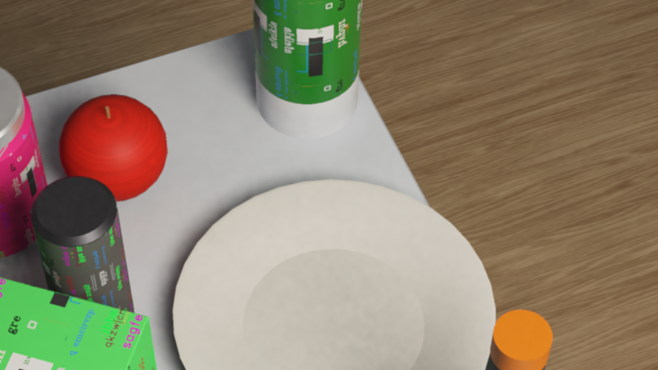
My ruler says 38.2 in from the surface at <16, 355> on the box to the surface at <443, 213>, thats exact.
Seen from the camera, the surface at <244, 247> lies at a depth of 38.5 in.
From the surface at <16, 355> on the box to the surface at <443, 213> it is 38.2 in.
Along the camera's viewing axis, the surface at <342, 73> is 39.5 in out.
